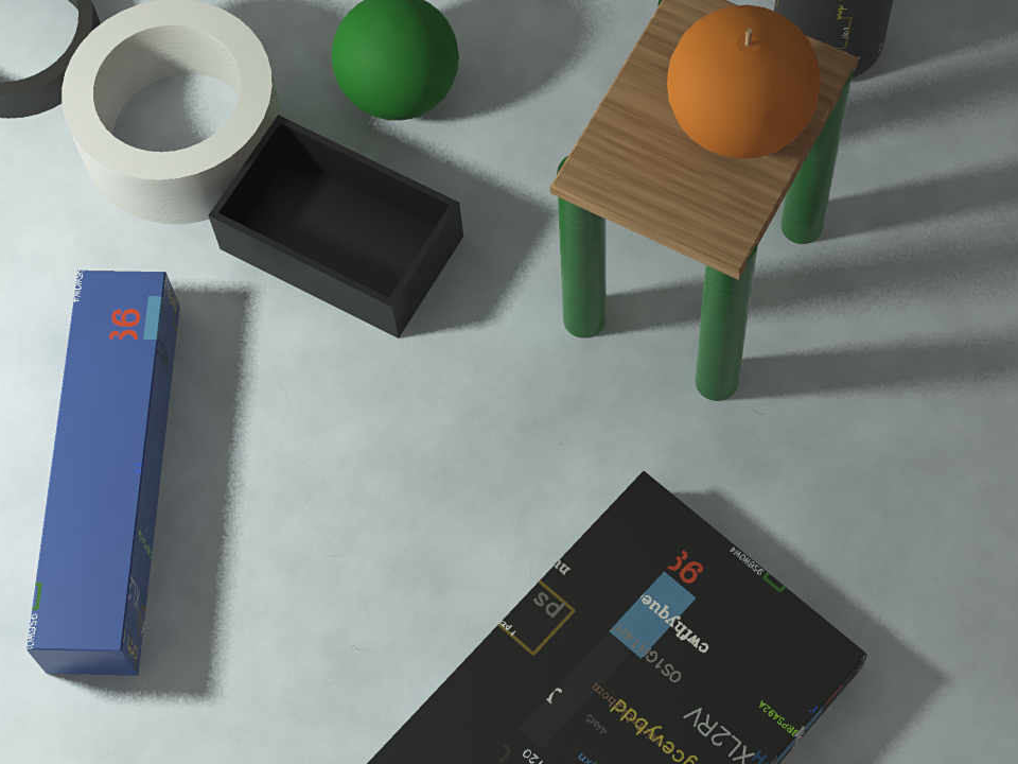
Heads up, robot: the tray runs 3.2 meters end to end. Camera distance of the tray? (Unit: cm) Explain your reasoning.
3.2 meters can't be right, so I'll go by the picture.
Physical span ≈ 11.5 cm
Endpoints: (237, 174), (438, 275)
Span in the image = √((438 − 237)² + (275 − 174)²) = 225 px
Focal length ≈ 2180 px
Depth = focal length × physical span ÷ span in the image = 2180 × 11.5 ÷ 225 = 111.4 cm
